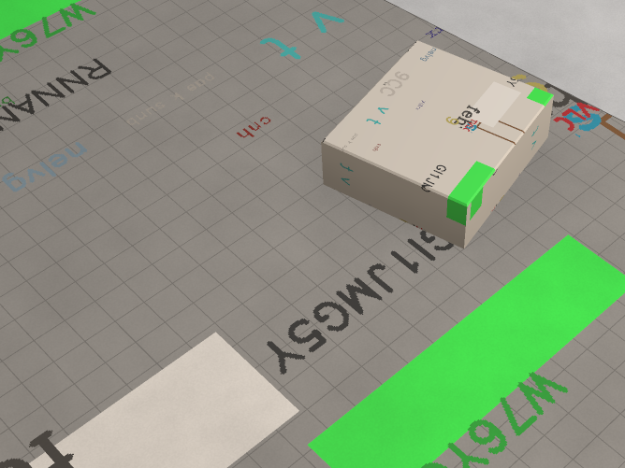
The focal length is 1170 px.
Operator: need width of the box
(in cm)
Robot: 8
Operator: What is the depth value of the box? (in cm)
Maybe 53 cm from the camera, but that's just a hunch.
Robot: 51
